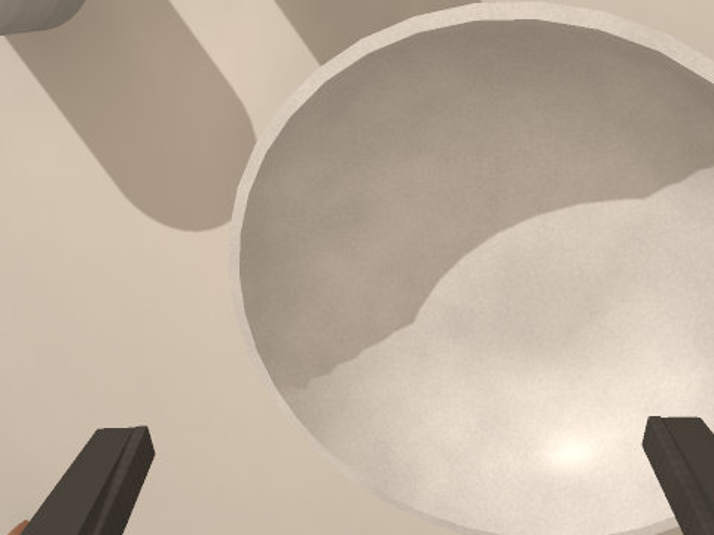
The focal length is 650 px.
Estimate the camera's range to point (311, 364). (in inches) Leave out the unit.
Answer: 7.2
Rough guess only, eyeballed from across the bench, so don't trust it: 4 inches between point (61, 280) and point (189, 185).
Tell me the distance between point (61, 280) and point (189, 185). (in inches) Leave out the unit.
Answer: 2.8
